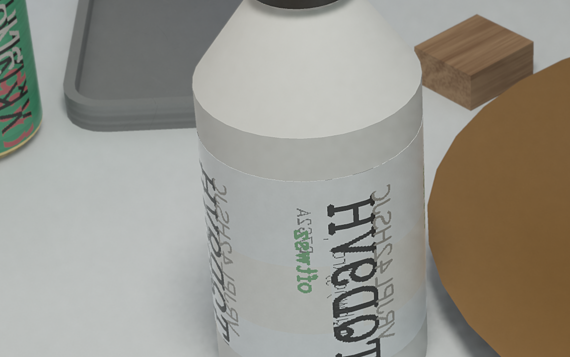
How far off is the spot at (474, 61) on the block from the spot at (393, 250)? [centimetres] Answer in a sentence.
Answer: Going straight from the spot at (474, 61) on the block to the spot at (393, 250) covers 16.8 centimeters.
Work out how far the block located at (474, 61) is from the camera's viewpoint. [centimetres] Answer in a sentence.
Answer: The z-distance from the camera to the block located at (474, 61) is 70.1 centimeters.
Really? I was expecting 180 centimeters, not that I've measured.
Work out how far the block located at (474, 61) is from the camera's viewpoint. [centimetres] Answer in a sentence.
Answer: The camera sees the block located at (474, 61) at a depth of 70.1 centimeters.
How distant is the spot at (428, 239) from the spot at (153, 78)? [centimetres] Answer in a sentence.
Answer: Measured in 3D, the distance from the spot at (153, 78) to the spot at (428, 239) is 14.1 centimeters.
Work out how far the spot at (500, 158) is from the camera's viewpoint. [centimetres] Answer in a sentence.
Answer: The distance from the camera to the spot at (500, 158) is 65.2 centimeters.
